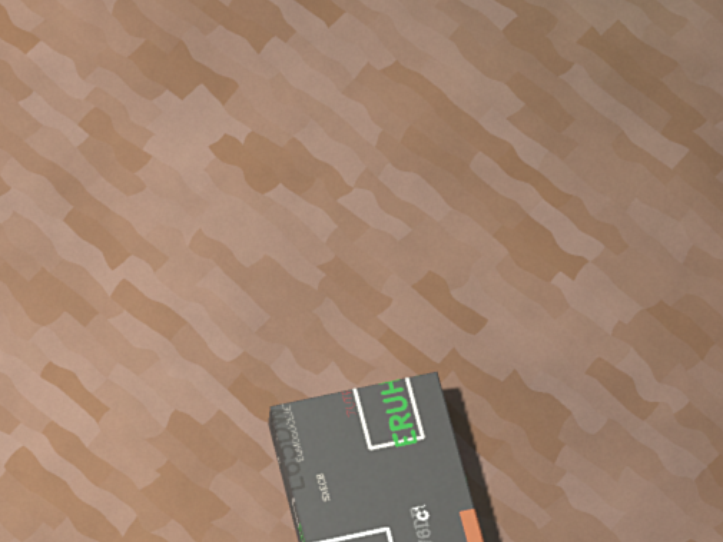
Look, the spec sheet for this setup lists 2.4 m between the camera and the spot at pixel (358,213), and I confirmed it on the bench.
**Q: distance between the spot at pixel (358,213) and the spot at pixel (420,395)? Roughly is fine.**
0.1 m.

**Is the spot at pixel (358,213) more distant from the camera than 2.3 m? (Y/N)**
Y.

